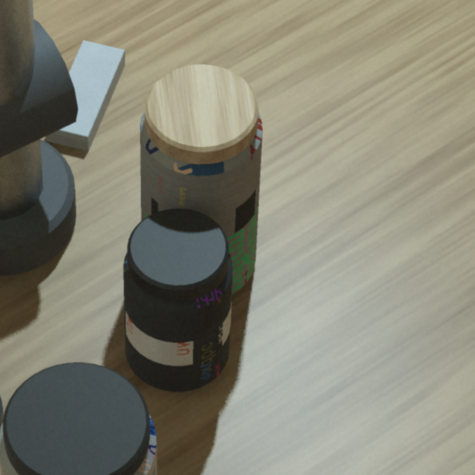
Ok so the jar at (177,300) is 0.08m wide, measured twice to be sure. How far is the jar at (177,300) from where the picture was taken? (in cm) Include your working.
True size: about 8.0 cm (given)
Opposite edges: (123, 300), (231, 300)
Size in pixels = 231 - 123 = 108 px
Focal length: about 2320 px
Depth = focal length * true size / size in pixels = 2320 * 8.0 / 108 = 171.9 cm
